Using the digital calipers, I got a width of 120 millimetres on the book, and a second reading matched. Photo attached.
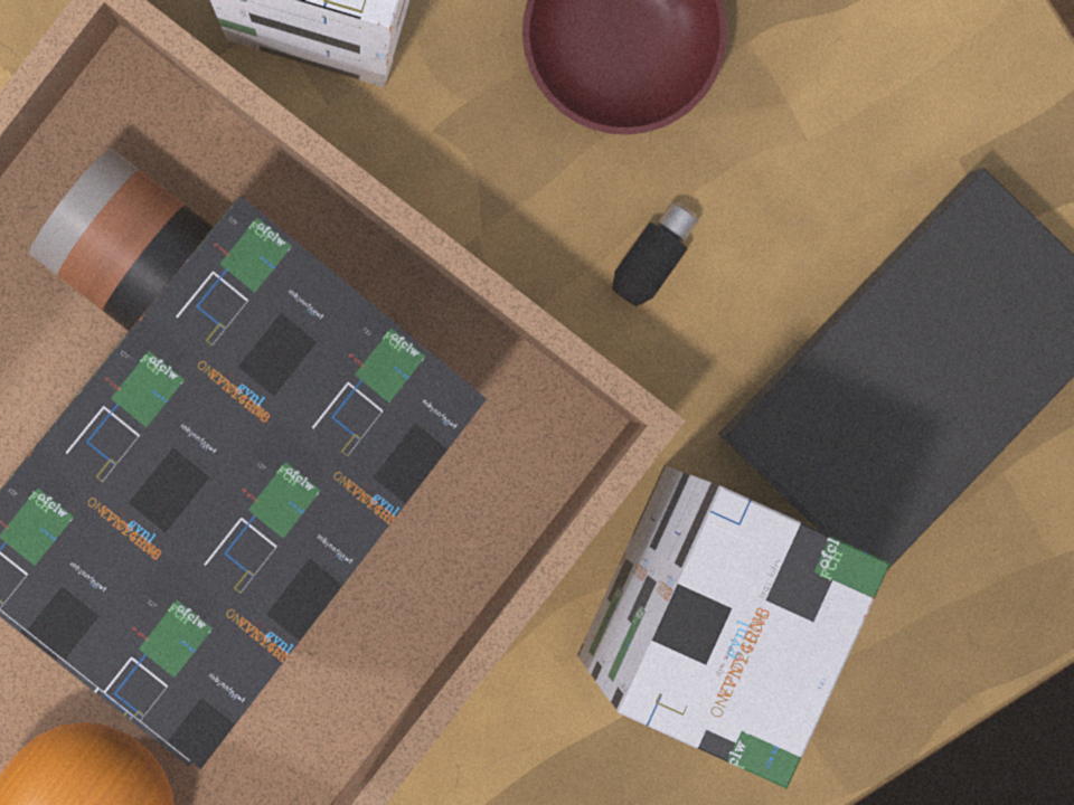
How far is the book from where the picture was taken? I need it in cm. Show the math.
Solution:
Real span ~ 12.0 cm (as stated)
Edge pixels: (88, 380), (342, 584)
Span in pixels = sqrt((342 - 88)**2 + (584 - 380)**2) = 326 px
Focal length ~ 2690 px
Depth = focal length * real span / span in pixels = 2690 * 12.0 / 326 = 99.0 cm
